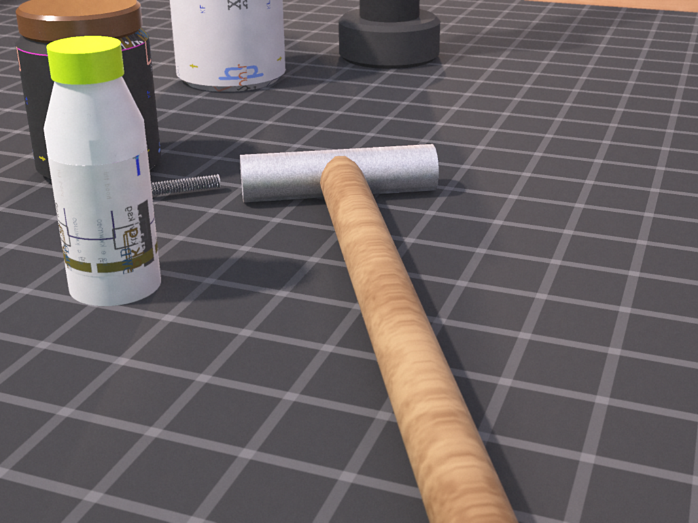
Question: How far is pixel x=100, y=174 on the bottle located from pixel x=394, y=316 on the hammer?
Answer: 141 millimetres

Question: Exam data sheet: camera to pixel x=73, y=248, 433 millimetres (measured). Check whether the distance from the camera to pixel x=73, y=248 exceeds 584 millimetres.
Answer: No

